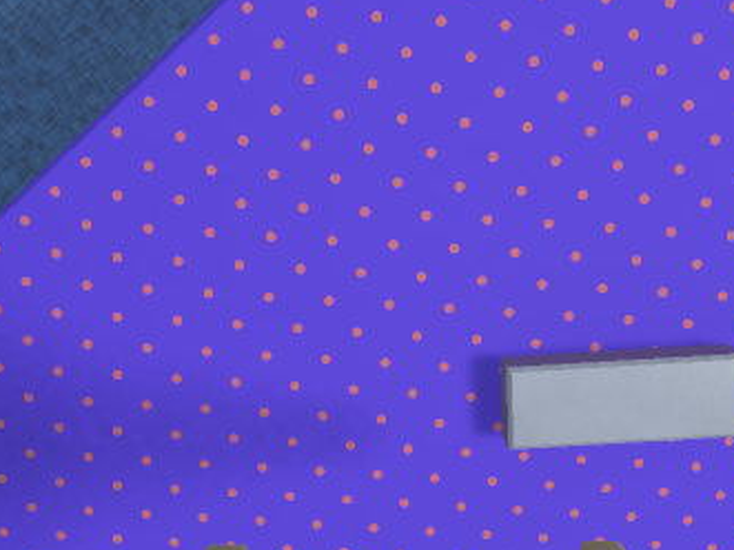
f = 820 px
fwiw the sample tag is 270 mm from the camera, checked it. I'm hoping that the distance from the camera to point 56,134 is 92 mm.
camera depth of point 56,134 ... 886 mm
